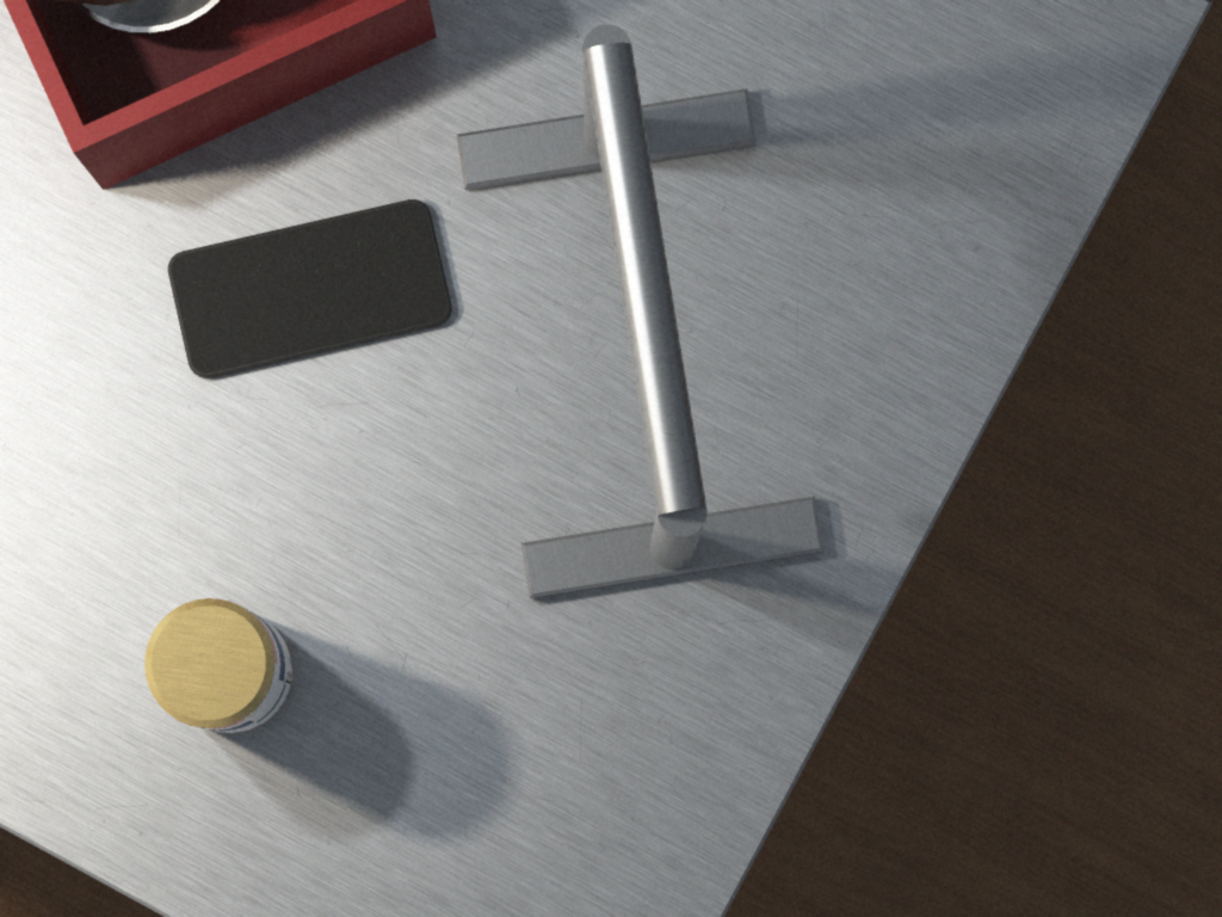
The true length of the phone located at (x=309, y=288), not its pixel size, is 0.15m.
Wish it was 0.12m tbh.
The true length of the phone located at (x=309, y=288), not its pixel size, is 0.15m.
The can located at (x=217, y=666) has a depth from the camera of 1.97m.
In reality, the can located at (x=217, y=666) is 0.06m wide.
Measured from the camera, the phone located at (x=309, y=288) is 2.1m away.
